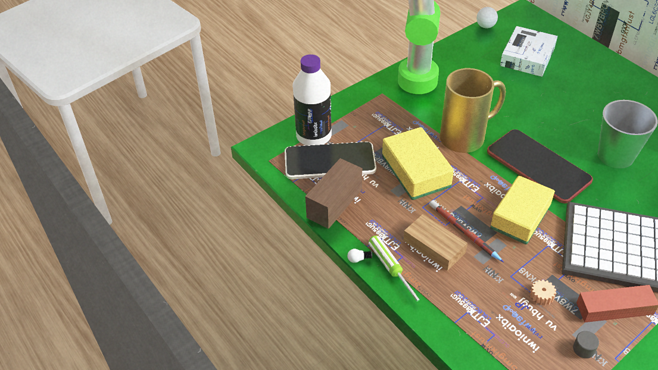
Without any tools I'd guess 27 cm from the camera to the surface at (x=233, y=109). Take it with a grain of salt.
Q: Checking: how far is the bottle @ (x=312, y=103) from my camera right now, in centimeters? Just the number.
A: 116
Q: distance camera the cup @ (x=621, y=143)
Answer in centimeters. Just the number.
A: 113
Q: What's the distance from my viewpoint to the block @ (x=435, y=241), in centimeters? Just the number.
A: 105
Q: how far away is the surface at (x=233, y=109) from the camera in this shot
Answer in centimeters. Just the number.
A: 237
